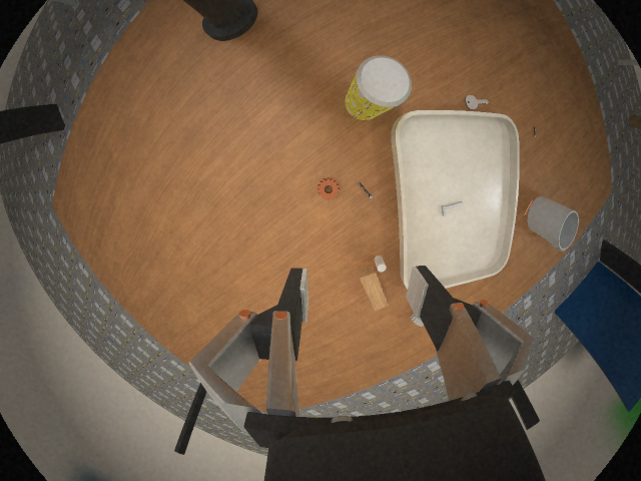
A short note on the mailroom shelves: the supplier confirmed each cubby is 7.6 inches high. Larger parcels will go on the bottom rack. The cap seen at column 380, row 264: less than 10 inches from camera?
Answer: No.
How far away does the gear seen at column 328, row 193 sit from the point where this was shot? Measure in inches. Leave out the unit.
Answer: 12.9
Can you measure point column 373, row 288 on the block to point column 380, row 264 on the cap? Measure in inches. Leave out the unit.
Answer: 1.9
